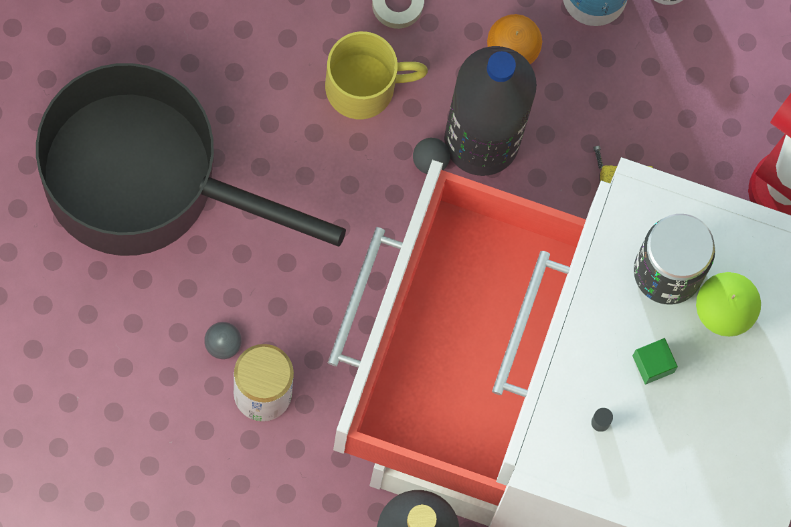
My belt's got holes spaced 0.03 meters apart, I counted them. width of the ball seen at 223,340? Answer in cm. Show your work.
Distance ~ 422.2 cm
Edges: (204, 340), (241, 340)
Apparent size = 241 - 204 = 37 px
Focal length ~ 3730 px
Physical size = distance * apparent size / focal length = 422.2 * 37 / 3730 = 4.2 cm
